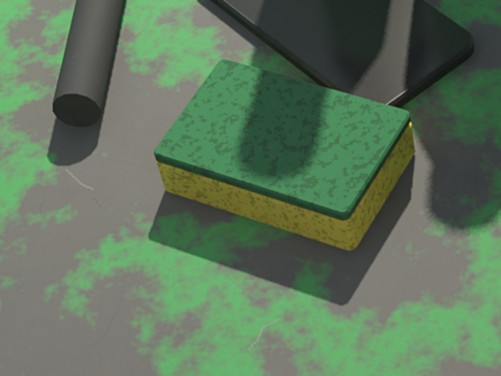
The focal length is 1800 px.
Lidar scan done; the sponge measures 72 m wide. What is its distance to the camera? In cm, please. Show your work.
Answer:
72 m can't be right, so I'll go by the picture.
Actual size ~ 7.2 cm
Endpoints: (261, 221), (306, 82)
Size in pixels = sqrt((306 - 261)**2 + (221 - 82)**2) = 146 px
Distance = focal length * actual size / size in pixels = 1800 * 7.2 / 146 = 88.8 cm
